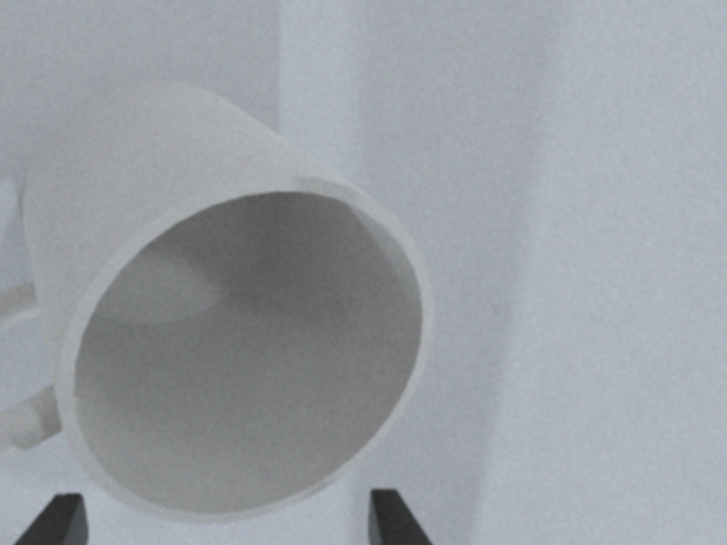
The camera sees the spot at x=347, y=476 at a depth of 0.311 m.
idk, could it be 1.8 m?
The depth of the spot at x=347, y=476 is 0.311 m.
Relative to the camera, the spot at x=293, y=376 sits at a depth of 0.198 m.
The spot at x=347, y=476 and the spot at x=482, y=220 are 0.124 m apart.
